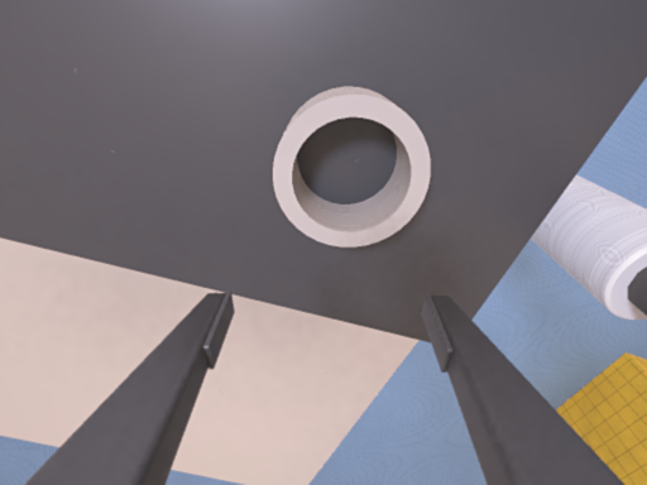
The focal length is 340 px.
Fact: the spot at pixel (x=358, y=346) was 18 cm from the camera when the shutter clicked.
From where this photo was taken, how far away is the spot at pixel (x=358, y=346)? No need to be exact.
18 cm
